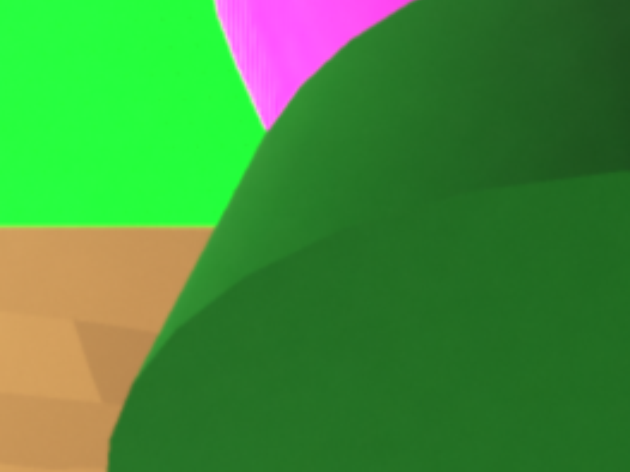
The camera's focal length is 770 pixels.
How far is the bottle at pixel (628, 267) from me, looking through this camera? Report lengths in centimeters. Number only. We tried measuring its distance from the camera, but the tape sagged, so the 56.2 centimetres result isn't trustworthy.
1.4
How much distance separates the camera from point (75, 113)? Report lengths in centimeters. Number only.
25
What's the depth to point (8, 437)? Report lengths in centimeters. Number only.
37.4
